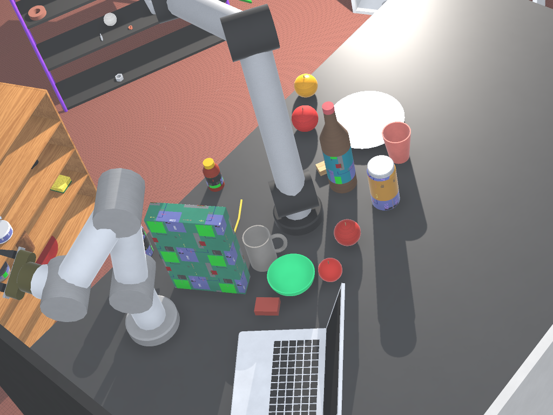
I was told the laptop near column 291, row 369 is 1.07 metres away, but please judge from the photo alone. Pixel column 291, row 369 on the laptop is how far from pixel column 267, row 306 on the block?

0.19 metres.

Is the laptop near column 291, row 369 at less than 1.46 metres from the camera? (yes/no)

No.

